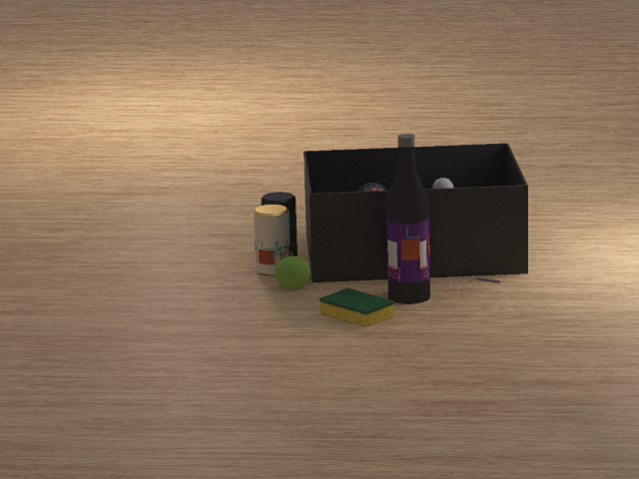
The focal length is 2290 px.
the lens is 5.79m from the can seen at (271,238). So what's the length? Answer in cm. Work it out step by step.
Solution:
Depth ≈ 579.0 cm, as given
Opposite edges: (270, 204), (273, 275)
Size in the image = √((273 - 270)² + (275 - 204)²) = 71 px
Actual size = depth × size in the image / focal length = 579.0 × 71 / 2290 = 18.0 cm
